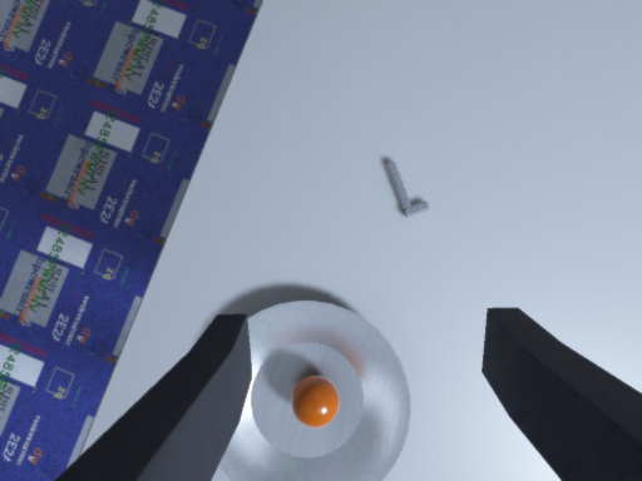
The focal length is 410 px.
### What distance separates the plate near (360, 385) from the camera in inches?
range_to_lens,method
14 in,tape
14 in

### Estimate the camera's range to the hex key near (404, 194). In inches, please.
about 14.1 in

